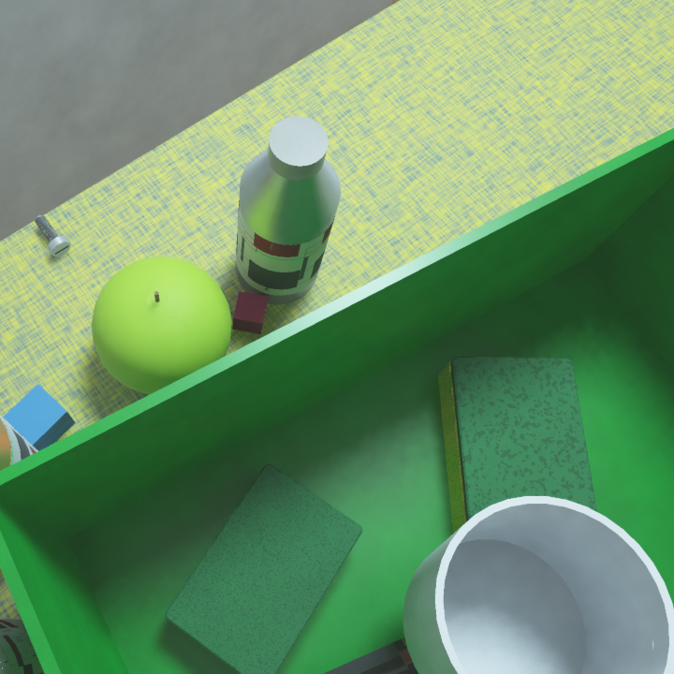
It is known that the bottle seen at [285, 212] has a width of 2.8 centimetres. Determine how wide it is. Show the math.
True size = 2.8 cm, as given
No estimate is needed, so the answer is 2.8 cm.
